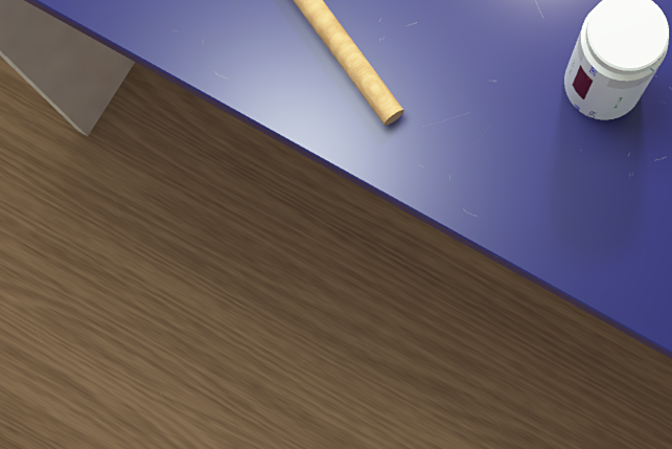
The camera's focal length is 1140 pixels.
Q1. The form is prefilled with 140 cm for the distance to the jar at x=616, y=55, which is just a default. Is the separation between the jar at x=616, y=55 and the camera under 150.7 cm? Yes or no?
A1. yes

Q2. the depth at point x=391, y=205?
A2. 197.9 cm

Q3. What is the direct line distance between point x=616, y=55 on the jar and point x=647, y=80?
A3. 5.5 cm

